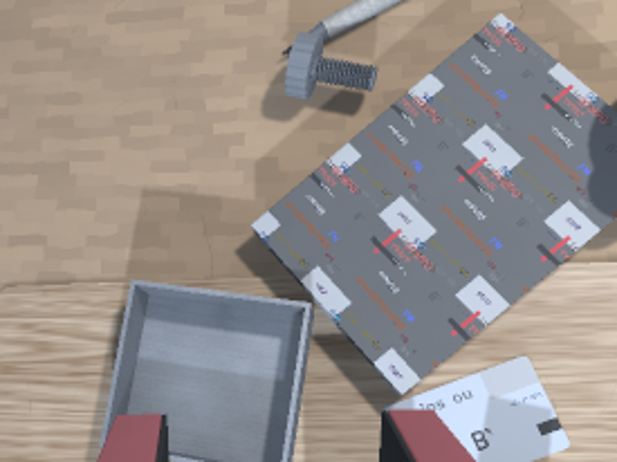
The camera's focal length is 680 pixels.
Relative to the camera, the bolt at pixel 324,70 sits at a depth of 43 cm.
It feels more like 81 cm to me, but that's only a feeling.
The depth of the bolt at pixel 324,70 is 43 cm.
